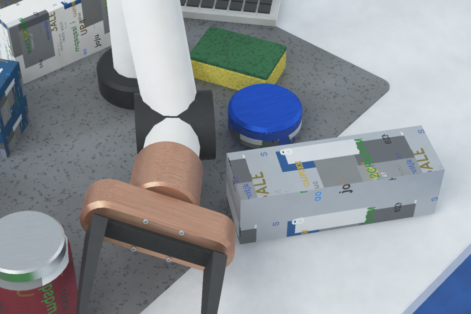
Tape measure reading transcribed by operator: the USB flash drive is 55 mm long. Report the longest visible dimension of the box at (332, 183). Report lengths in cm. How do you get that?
Depth ≈ 95.5 cm
Endpoints: (227, 199), (443, 165)
Apparent size = sqrt((443 - 227)^2 + (199 - 165)^2) = 219 px
Focal length ≈ 930 px
Physical size = depth * apparent size / focal length = 95.5 * 219 / 930 = 22.5 cm
